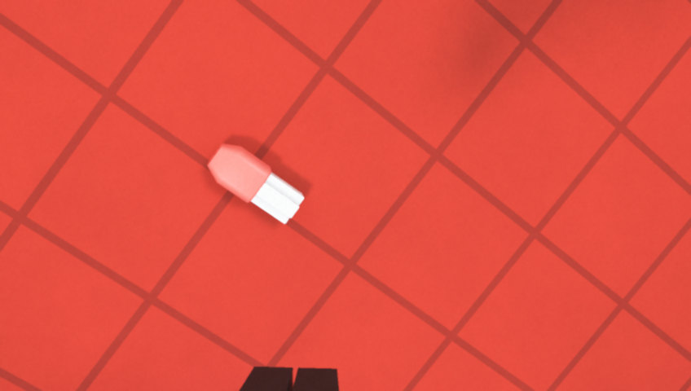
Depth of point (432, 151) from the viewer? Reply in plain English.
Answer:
Approximately 252 millimetres.
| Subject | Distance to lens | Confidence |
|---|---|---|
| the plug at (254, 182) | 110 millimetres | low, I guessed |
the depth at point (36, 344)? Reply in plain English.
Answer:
Depth: 243 millimetres.
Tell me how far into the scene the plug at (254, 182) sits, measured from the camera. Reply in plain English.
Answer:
It's about 231 millimetres away.
